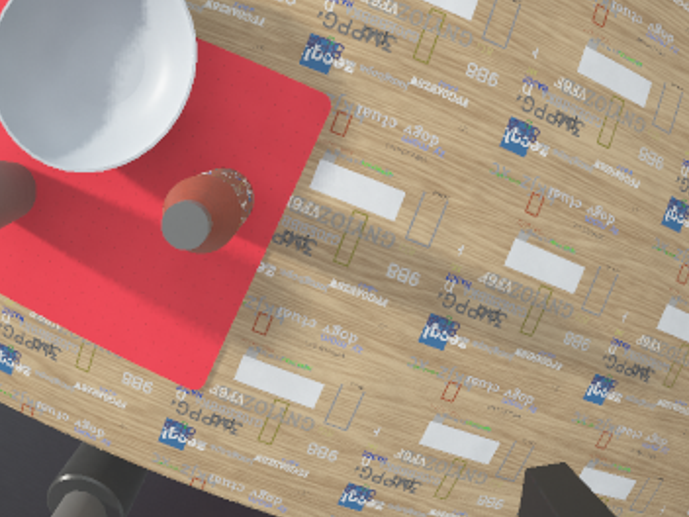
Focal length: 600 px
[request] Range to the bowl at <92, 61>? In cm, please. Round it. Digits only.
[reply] 49
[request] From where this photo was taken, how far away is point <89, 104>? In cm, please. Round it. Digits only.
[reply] 50
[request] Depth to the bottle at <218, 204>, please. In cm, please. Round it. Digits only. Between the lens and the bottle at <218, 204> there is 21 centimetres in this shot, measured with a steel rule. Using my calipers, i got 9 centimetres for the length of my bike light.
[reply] 21
